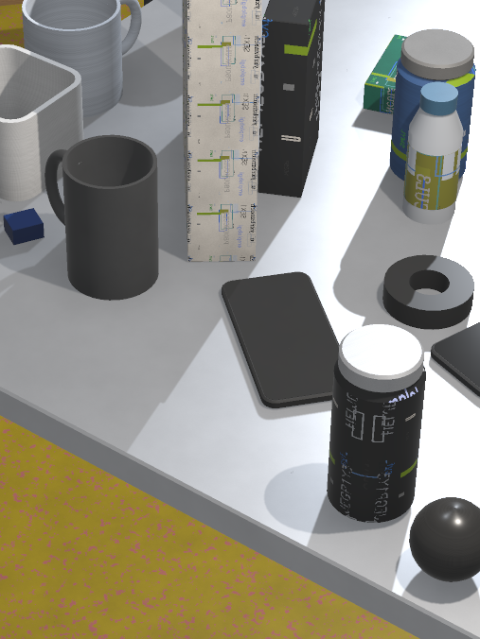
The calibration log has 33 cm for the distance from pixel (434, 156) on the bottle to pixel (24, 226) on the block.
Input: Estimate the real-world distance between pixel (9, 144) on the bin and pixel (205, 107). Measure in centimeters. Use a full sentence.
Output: Between pixel (9, 144) on the bin and pixel (205, 107), the distance is 20 cm.
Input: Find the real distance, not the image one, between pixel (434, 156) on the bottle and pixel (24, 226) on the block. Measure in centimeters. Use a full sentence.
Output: In the real scene, pixel (434, 156) on the bottle and pixel (24, 226) on the block are separated by 33 cm, point to point.
